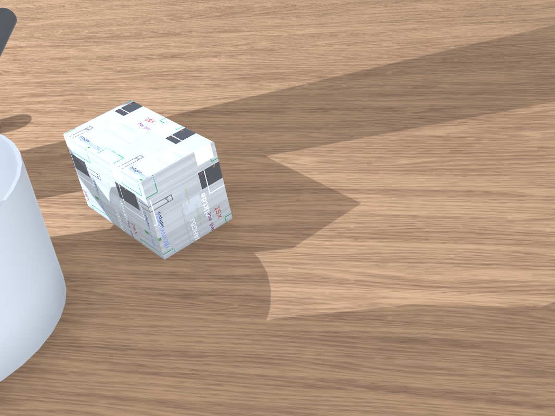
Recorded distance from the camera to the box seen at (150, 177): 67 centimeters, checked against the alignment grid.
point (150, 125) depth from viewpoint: 73.6 centimeters
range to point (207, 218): 72.1 centimeters
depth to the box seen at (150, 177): 67 centimeters
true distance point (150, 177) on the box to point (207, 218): 7.2 centimeters
